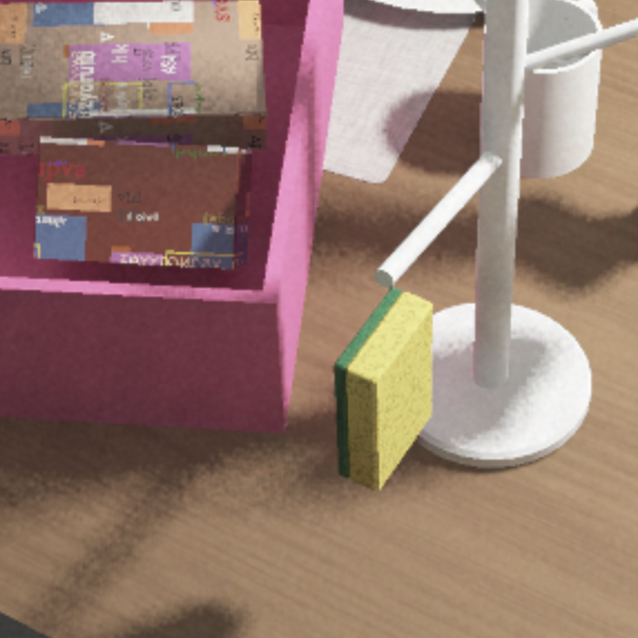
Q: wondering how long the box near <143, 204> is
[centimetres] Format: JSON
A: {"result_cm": 13}
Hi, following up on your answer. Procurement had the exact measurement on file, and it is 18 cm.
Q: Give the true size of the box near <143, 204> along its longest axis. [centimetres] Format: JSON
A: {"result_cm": 18}
